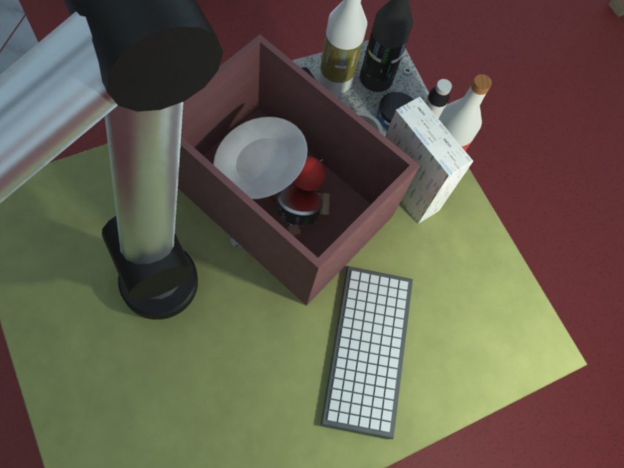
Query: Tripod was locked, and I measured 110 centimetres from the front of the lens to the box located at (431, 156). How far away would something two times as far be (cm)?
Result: It works out to 220 centimetres.
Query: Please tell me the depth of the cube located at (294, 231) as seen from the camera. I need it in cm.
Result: That's 122.1 centimetres.
